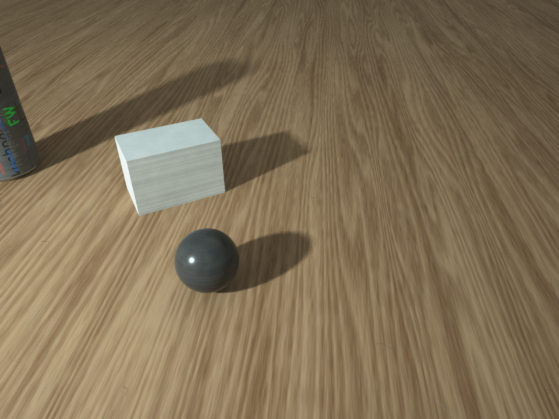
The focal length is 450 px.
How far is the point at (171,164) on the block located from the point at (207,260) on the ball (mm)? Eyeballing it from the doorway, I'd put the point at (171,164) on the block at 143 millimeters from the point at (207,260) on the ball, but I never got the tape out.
109 millimeters
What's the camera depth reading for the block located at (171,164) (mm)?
336 millimeters
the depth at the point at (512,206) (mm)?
354 millimeters
